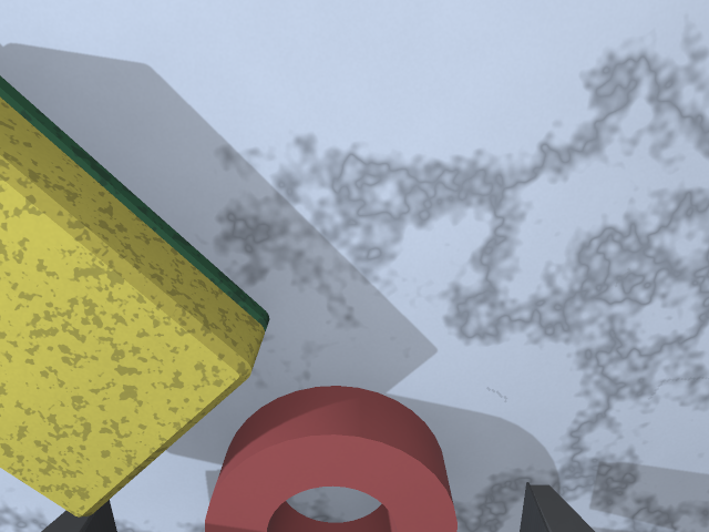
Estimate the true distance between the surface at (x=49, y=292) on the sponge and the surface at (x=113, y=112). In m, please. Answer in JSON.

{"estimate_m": 0.039}

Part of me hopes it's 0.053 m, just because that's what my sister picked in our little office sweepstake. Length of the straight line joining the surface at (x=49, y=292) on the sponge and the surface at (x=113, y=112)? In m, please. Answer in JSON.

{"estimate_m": 0.039}

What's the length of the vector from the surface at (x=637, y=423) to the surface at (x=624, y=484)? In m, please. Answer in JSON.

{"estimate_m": 0.021}

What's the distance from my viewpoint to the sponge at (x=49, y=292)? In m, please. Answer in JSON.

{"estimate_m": 0.097}

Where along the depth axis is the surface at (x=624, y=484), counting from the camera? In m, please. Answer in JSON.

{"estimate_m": 0.146}

